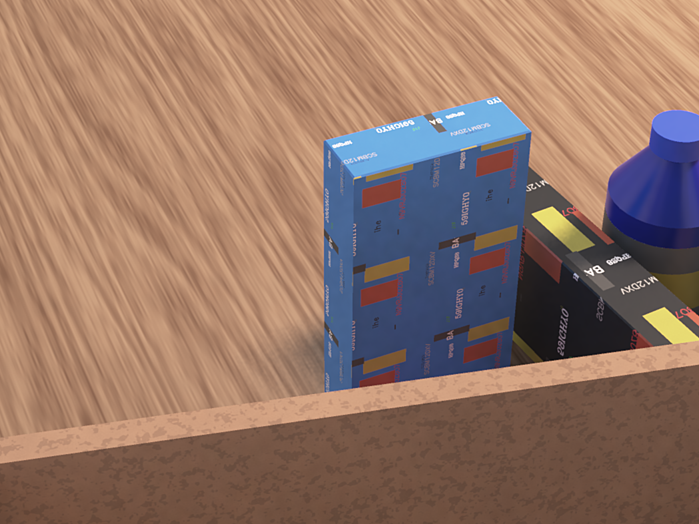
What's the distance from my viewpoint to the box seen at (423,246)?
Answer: 799 millimetres
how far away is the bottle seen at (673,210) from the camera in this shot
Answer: 847 millimetres
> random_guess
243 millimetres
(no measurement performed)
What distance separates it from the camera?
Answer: 847 millimetres
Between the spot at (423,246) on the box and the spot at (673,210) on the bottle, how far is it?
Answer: 143 millimetres
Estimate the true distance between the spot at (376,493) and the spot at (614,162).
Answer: 458 millimetres
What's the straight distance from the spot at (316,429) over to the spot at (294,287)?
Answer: 330 millimetres
